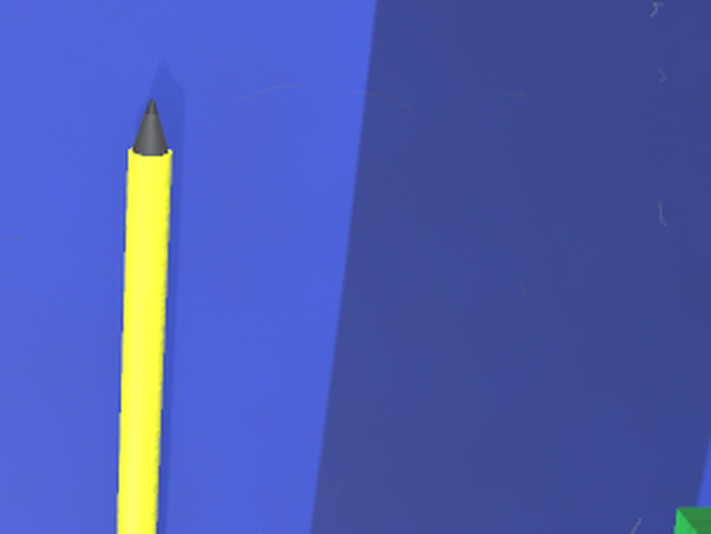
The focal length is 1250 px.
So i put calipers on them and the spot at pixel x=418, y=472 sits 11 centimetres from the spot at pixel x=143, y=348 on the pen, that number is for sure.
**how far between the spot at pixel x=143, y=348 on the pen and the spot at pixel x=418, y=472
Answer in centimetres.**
11 centimetres.

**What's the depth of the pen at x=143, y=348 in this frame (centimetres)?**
37.3 centimetres.

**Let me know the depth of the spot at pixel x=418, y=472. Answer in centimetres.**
42.6 centimetres.

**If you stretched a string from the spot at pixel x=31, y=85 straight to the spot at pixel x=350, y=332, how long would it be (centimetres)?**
12.8 centimetres.

